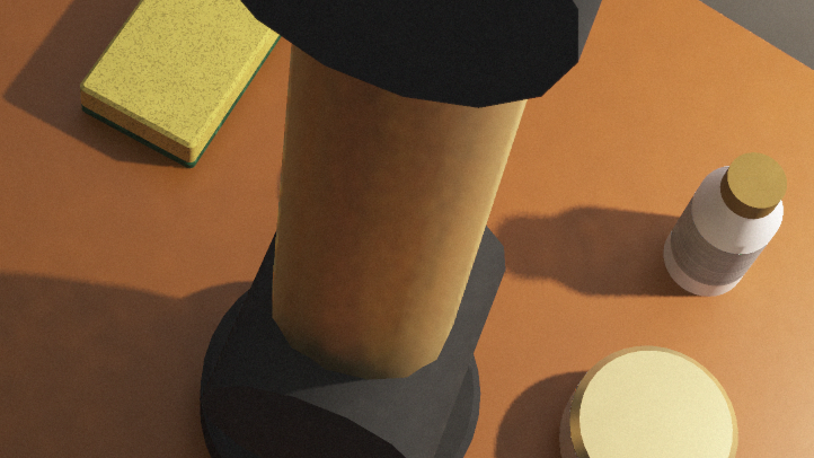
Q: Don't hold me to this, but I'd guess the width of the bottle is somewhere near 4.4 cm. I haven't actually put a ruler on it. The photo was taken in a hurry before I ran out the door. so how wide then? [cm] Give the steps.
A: Depth: about 91.2 cm
Endpoints: (692, 199), (764, 247)
Apparent size = sqrt((764 - 692)^2 + (247 - 199)^2) = 87 px
Focal length: about 1830 px
Physical size = depth * apparent size / focal length = 91.2 * 87 / 1830 = 4.3 cm
